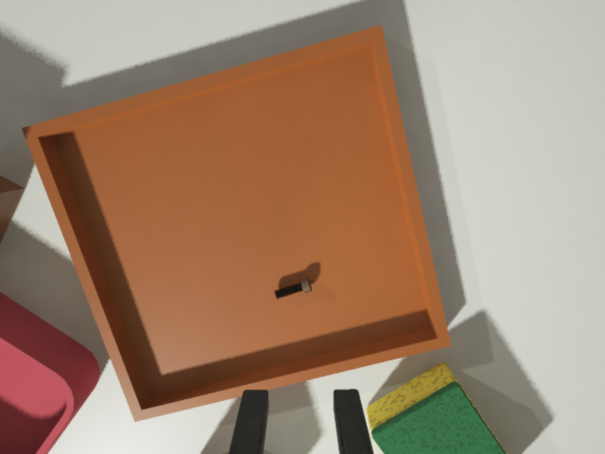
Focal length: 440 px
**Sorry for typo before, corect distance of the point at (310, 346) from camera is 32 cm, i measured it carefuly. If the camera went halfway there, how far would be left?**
16 cm

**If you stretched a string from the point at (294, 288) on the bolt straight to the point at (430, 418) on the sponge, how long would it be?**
around 12.8 cm

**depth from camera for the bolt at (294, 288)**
around 30.3 cm

